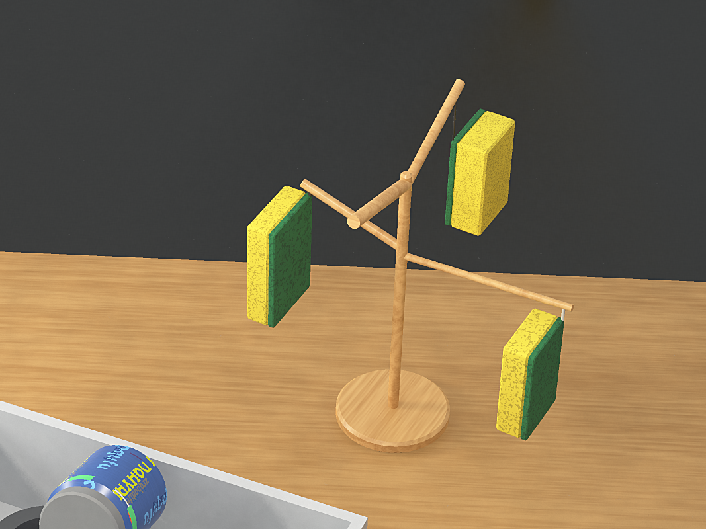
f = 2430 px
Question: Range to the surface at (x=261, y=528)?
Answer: 211 cm

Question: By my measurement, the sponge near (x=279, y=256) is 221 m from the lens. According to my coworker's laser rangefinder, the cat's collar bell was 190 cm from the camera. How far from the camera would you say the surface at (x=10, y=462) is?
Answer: 219 cm

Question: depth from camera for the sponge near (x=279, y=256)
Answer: Roughly 221 cm. The 221 m figure must have the wrong number or unit.

